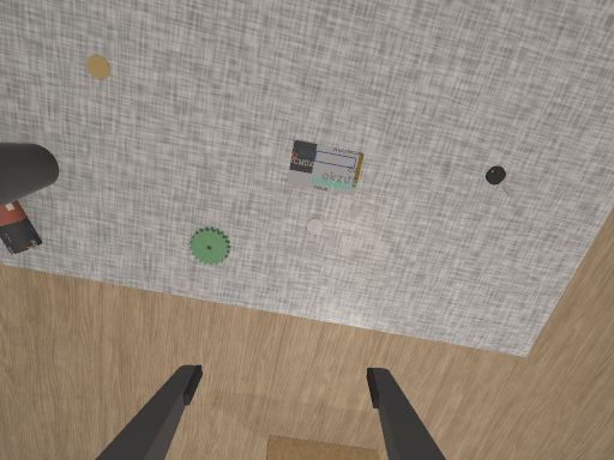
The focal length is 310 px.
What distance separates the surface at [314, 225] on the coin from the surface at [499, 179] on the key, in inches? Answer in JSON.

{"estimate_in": 9.3}

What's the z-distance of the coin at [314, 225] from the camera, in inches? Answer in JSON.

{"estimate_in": 16}

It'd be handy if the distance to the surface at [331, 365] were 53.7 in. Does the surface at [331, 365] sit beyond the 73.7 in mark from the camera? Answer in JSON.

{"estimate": false}

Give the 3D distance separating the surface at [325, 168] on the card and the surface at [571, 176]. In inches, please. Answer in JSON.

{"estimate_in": 12.2}

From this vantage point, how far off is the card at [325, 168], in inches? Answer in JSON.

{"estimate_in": 15}

